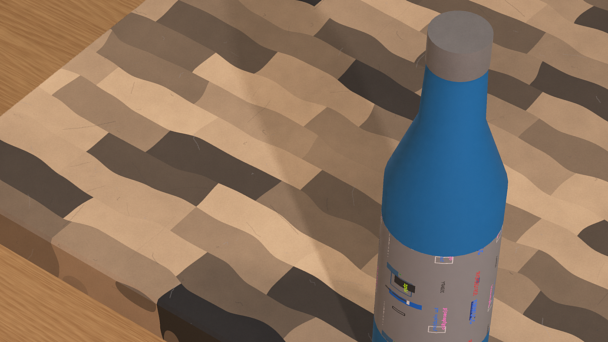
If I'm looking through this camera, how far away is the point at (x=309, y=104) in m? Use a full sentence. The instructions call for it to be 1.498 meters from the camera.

Along the camera's viewing axis, the point at (x=309, y=104) is 1.289 meters out.

